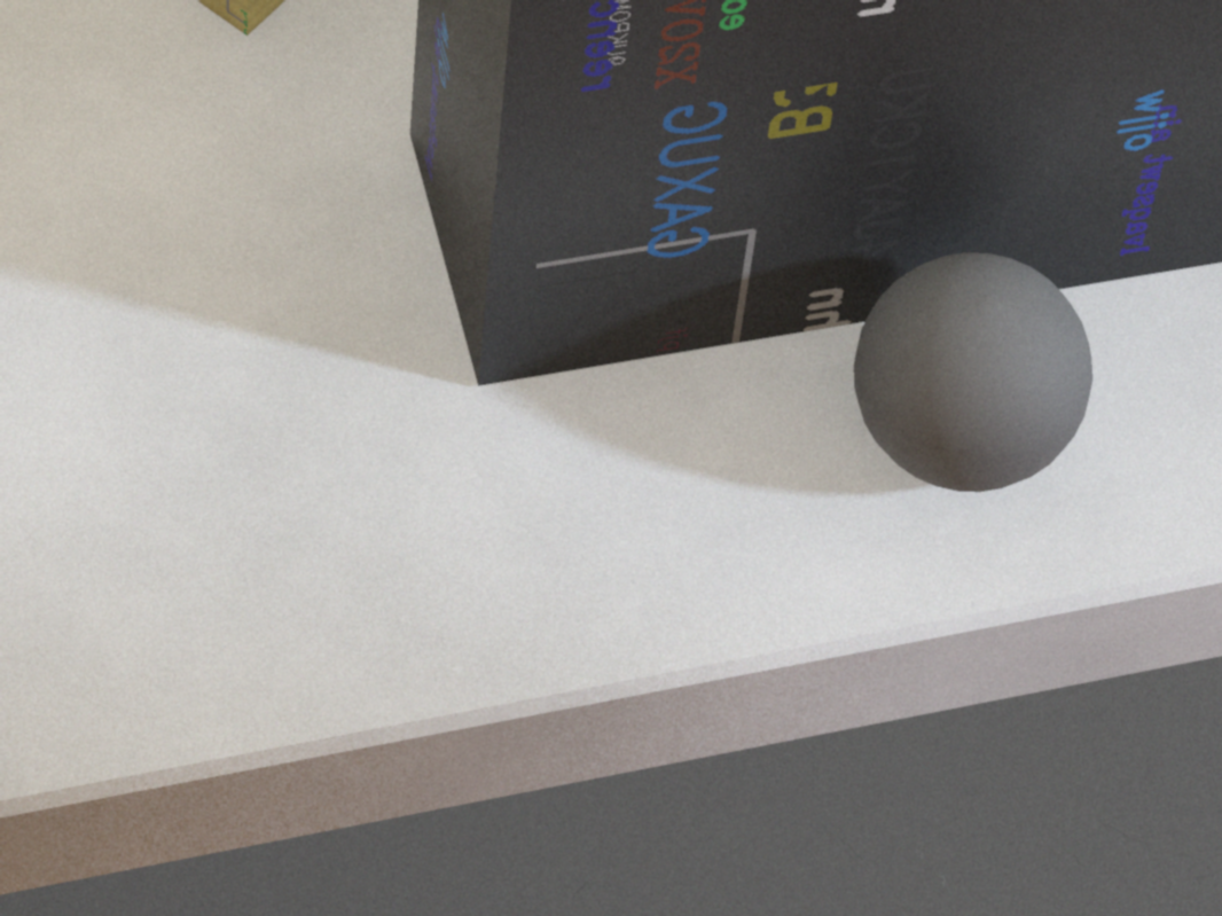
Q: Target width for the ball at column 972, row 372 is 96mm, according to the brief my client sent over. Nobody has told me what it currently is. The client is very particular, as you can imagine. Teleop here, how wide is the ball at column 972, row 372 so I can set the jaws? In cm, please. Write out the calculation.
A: Distance ≈ 93.9 cm
Opposite edges: (889, 456), (1057, 288)
Apparent size = √((1057 - 889)² + (456 - 288)²) = 238 px
Focal length ≈ 5680 px
Physical size = distance × apparent size / focal length = 93.9 × 238 / 5680 = 3.9 cm
